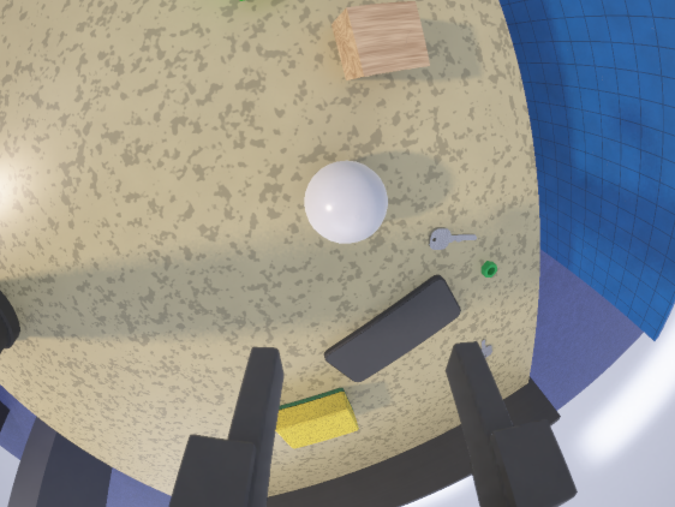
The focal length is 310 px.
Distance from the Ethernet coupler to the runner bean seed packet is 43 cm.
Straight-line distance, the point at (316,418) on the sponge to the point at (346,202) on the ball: 25.7 cm.
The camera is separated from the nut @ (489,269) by 30.8 cm.
